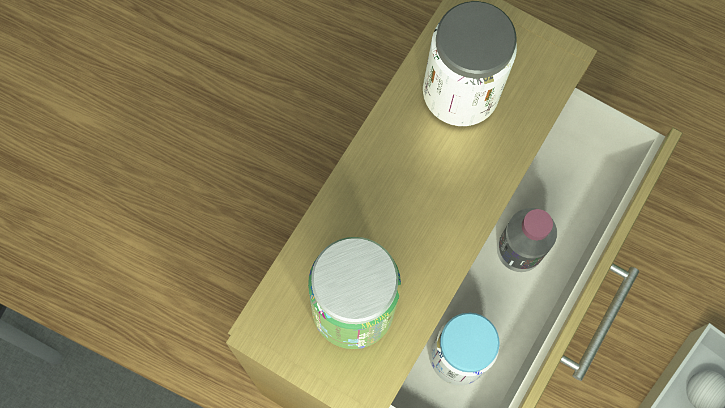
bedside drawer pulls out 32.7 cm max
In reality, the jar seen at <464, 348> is 6.1 cm wide.
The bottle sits 103.2 cm from the camera.
